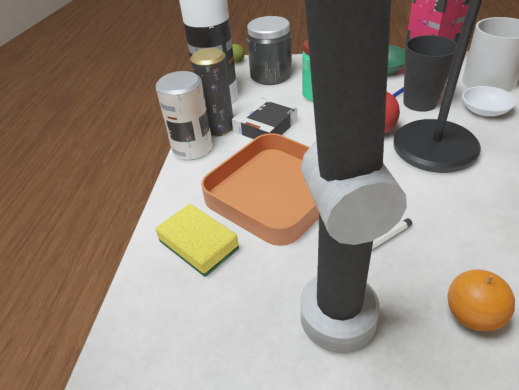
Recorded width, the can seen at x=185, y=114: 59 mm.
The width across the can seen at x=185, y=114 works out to 59 mm.
